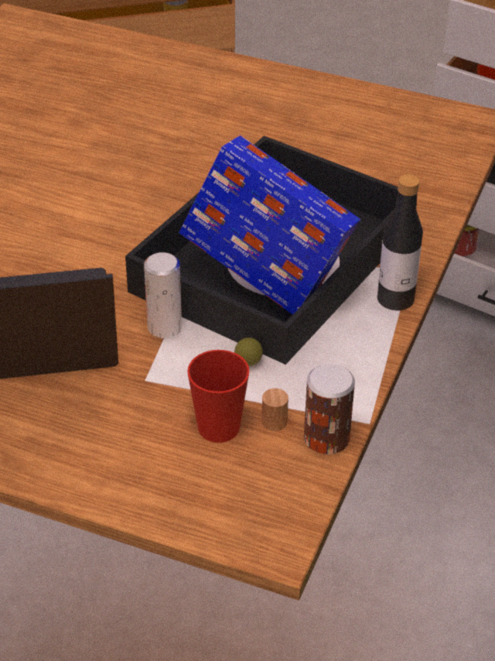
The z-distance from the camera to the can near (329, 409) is 1.83 metres.
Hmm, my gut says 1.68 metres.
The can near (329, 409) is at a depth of 1.83 metres.
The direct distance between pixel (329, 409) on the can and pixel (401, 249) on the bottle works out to 0.33 metres.
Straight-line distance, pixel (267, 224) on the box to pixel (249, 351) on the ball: 0.19 metres.
